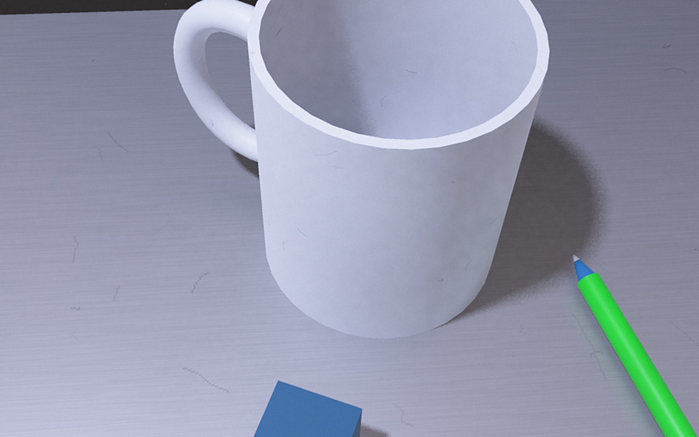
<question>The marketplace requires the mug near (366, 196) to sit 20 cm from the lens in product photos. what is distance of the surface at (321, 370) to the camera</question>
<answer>About 28.1 cm from the camera.</answer>
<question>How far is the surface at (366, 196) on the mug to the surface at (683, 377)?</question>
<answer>Around 13 cm, point to point.</answer>
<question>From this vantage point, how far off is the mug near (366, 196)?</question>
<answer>The depth is 22.8 cm.</answer>
